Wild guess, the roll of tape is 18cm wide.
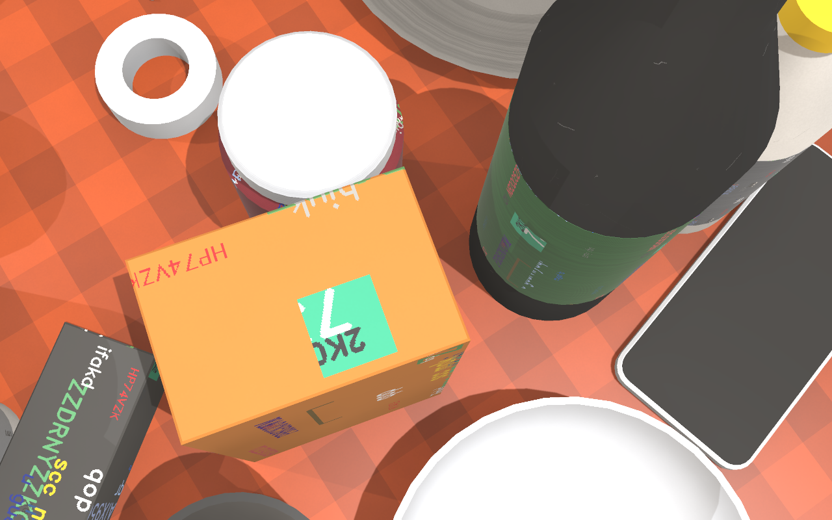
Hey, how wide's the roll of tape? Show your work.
Depth: about 45.1 cm
Endpoints: (111, 110), (209, 40)
Apparent span = sqrt((209 - 111)^2 + (110 - 40)^2) = 120 px
Focal length: about 940 px
Real span = depth * apparent span / focal length = 45.1 * 120 / 940 = 5.8 cm
